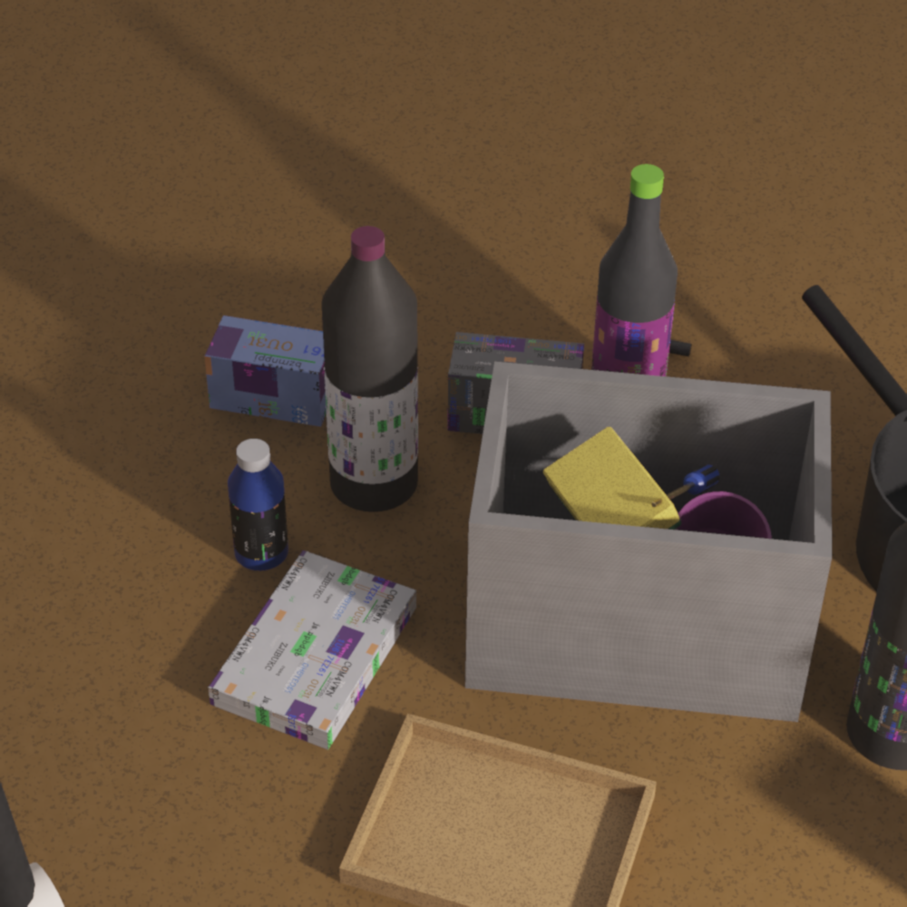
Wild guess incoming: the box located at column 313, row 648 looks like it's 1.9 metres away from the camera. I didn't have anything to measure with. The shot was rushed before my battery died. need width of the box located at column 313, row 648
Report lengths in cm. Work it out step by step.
Depth ≈ 188.4 cm
Endpoints: (259, 614), (369, 682)
Span in the image = √((369 − 259)² + (682 − 614)²) = 129 px
Focal length ≈ 2070 px
Real span = depth × span in the image / focal length = 188.4 × 129 / 2070 = 11.7 cm
